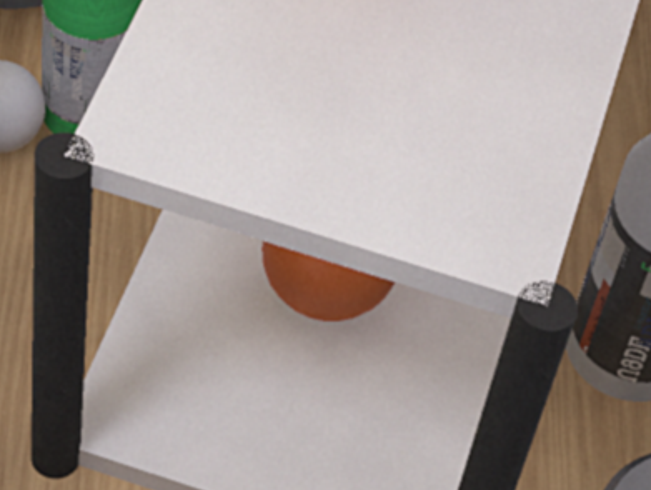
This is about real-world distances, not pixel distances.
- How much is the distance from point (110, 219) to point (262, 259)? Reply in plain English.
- Approximately 89 millimeters.
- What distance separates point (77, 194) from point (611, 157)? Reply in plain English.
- roughly 369 millimeters
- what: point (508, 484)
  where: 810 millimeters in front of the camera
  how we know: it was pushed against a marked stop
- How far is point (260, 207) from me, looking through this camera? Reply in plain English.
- That's 748 millimeters.
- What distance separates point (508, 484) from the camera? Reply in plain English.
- The camera is 810 millimeters from point (508, 484).
